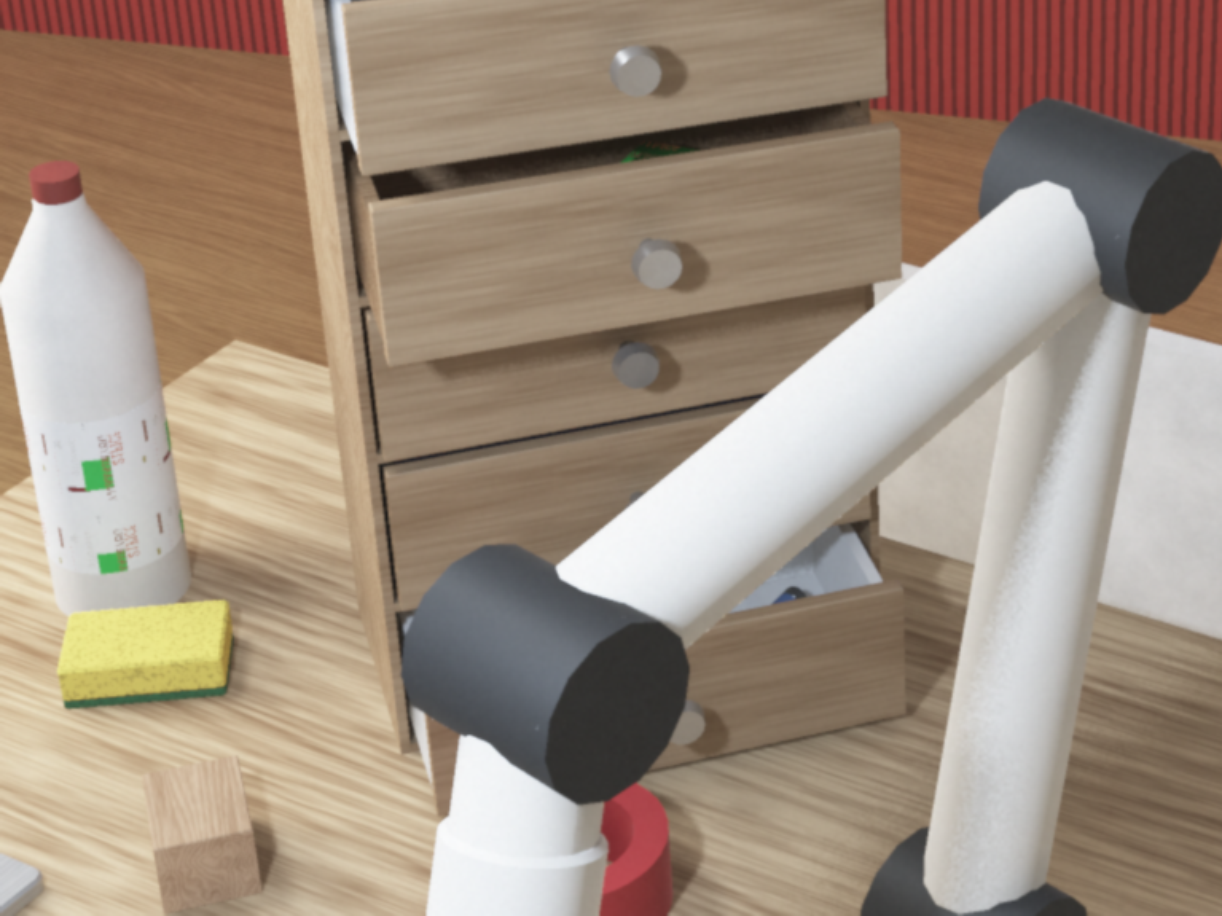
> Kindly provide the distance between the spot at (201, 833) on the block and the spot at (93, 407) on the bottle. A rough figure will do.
roughly 0.3m
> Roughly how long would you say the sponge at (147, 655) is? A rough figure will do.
roughly 0.1m
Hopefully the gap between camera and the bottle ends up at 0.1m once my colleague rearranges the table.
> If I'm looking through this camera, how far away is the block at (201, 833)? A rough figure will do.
roughly 1.7m
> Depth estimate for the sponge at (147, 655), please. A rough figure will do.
roughly 1.9m
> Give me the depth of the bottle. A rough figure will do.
roughly 1.9m
